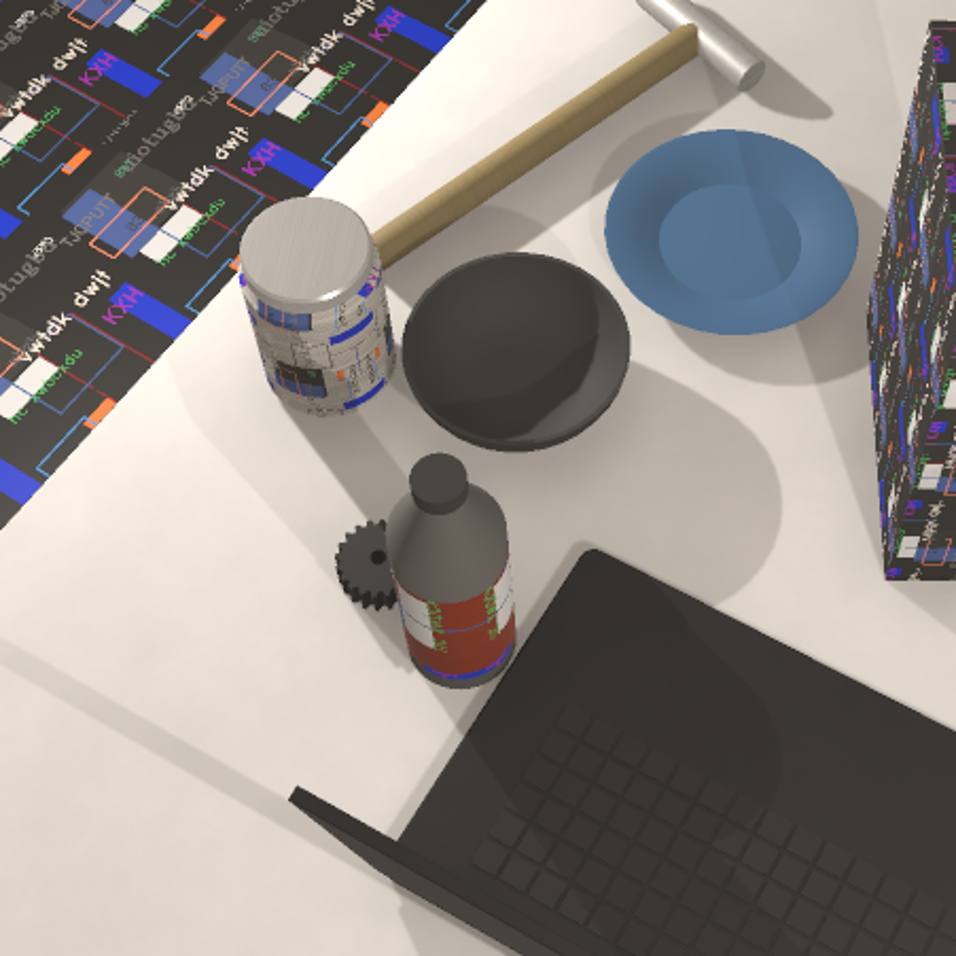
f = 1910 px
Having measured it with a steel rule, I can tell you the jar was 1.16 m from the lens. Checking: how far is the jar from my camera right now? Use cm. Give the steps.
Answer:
Depth = 116.0 cm (your figure)
No estimate is needed, so the answer is 116.0 cm.
